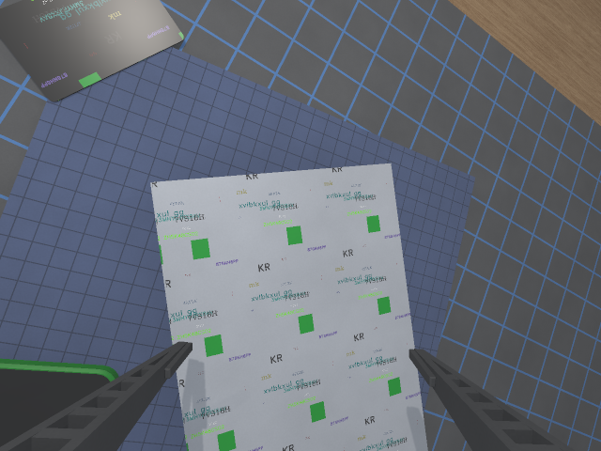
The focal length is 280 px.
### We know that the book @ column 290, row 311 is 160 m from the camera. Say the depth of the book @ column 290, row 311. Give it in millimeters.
160 m can't be right. It looks like about 164 mm.

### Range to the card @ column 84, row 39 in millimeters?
165 mm.

